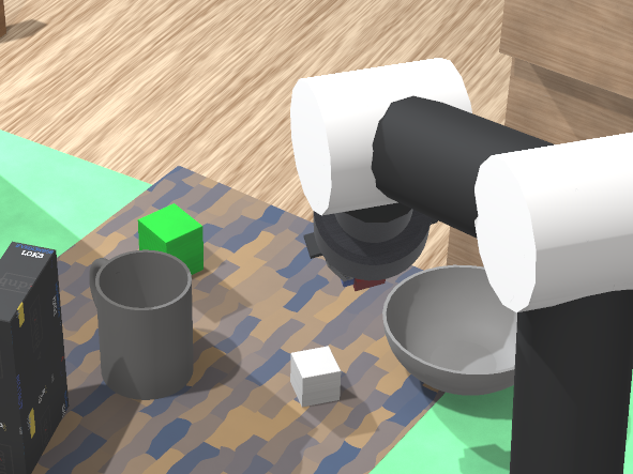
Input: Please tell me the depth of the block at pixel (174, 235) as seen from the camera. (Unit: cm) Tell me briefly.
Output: Roughly 155.1 centimeters.
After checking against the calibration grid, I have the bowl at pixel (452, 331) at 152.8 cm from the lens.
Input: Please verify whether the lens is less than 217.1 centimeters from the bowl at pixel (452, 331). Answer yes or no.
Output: yes
